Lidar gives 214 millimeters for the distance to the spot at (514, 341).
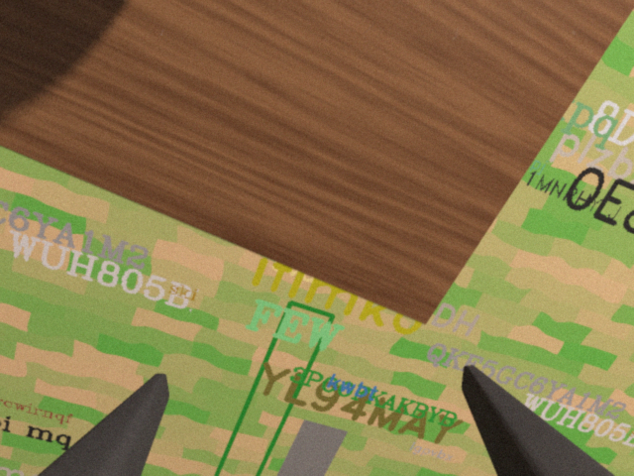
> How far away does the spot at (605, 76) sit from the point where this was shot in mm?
Around 173 millimeters.
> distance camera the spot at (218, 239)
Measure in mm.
Around 188 millimeters.
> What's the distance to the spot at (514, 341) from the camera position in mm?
214 millimeters.
